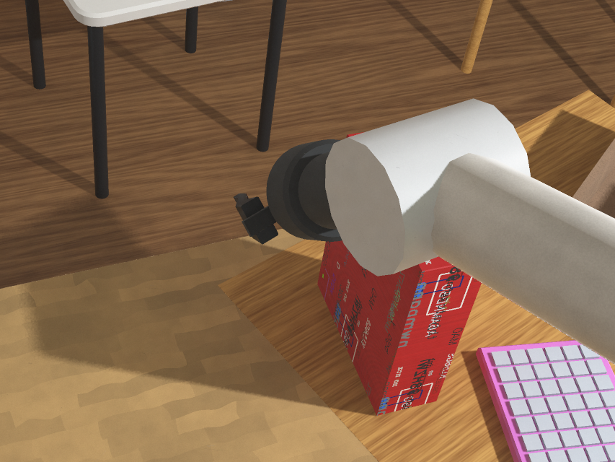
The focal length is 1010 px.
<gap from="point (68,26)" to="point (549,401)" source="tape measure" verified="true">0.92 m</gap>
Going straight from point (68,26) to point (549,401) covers 0.92 m.
